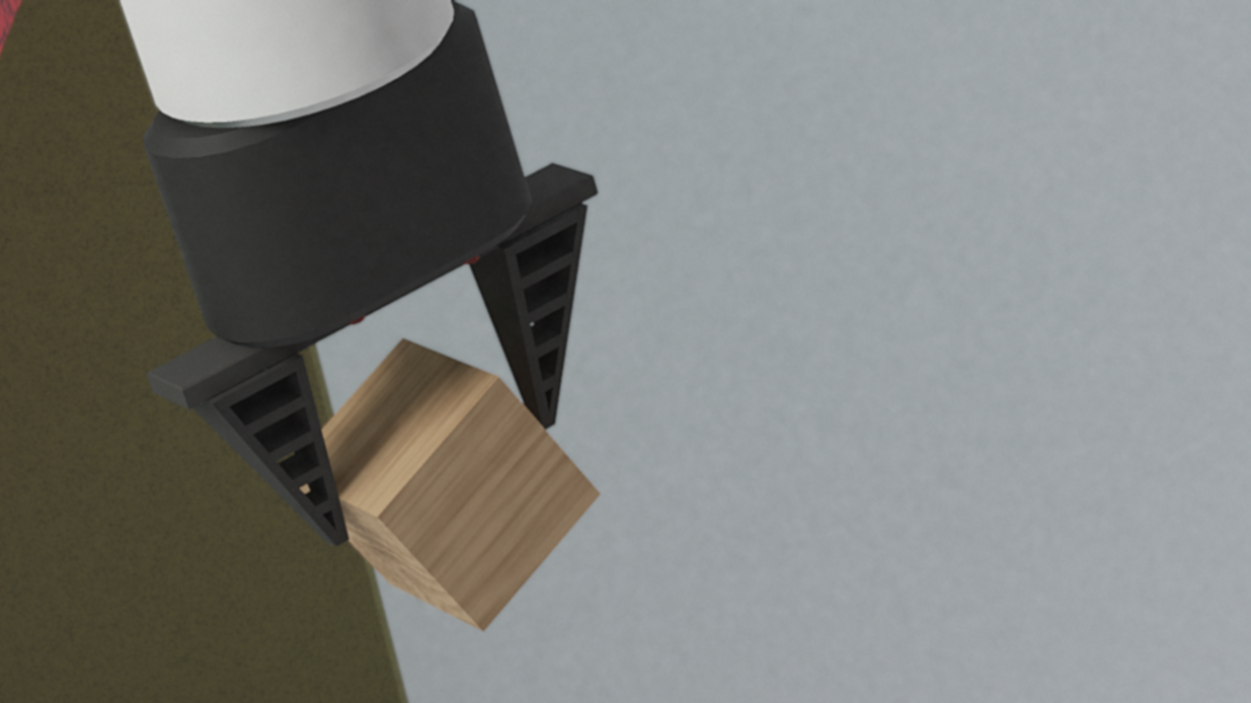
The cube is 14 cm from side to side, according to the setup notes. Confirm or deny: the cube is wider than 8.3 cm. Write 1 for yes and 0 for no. 1
